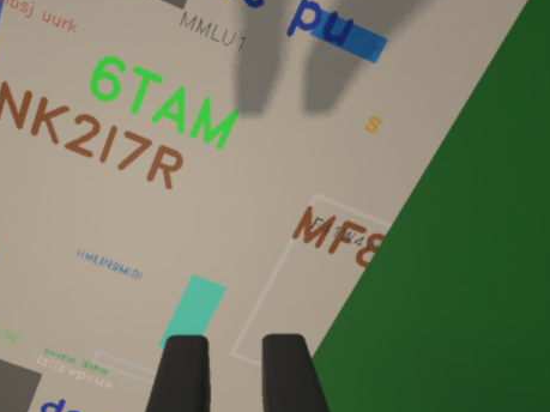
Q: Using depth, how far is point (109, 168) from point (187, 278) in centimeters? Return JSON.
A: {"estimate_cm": 5}
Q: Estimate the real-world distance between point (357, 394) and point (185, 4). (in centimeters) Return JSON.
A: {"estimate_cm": 15}
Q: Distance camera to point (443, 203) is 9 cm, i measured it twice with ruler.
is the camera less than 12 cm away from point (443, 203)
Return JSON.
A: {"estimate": true}
